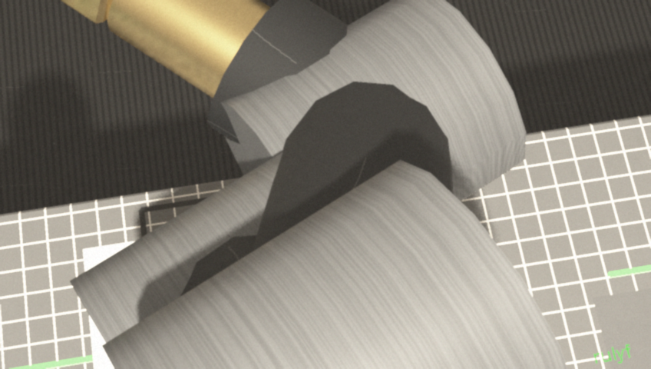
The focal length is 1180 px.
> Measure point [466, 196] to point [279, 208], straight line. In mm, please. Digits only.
157
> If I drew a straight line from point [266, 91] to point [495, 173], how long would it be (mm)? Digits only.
119
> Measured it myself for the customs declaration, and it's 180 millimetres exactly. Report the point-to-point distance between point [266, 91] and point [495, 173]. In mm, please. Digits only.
180
